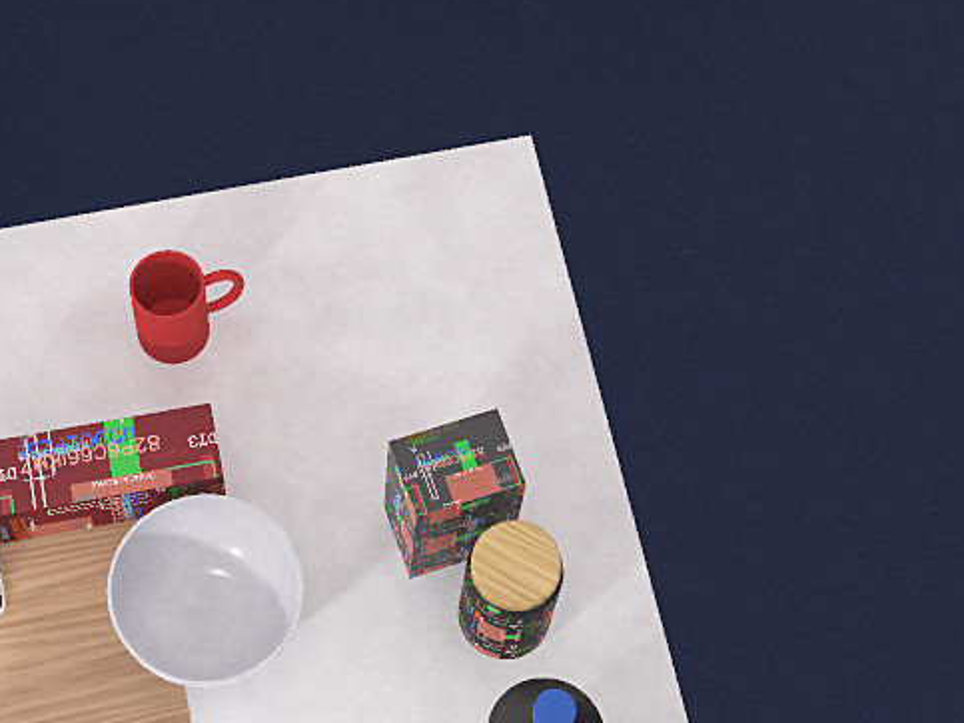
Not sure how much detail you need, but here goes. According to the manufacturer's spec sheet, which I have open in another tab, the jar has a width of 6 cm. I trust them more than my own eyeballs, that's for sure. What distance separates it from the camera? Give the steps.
True size = 6.0 cm (from the question)
Endpoints: (463, 580), (555, 598)
Size in pixels = √((555 − 463)² + (598 − 580)²) = 94 px
Focal length ≈ 2370 px
Depth = focal length × true size ÷ size in pixels = 2370 × 6.0 ÷ 94 = 151.3 cm
